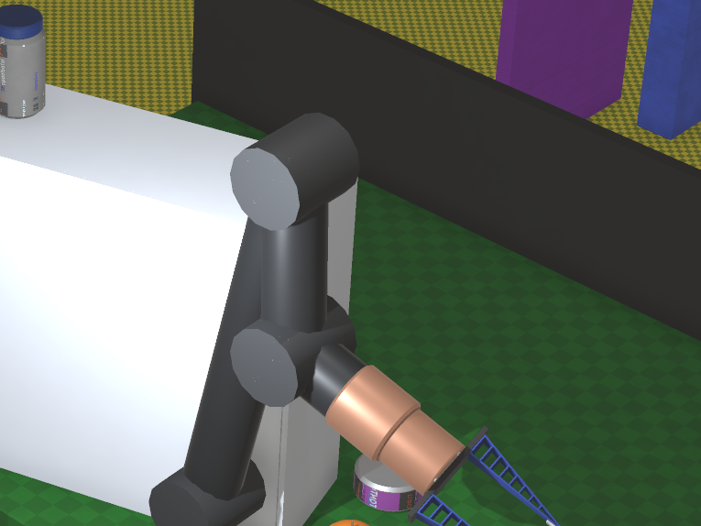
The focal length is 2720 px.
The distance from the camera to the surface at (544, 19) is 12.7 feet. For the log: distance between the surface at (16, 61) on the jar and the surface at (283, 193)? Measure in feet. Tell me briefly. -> It comes to 1.1 feet.
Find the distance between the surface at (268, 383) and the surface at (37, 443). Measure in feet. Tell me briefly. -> Straight line: 1.2 feet.
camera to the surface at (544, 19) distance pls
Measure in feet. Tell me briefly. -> Using the given value, 12.7 feet.
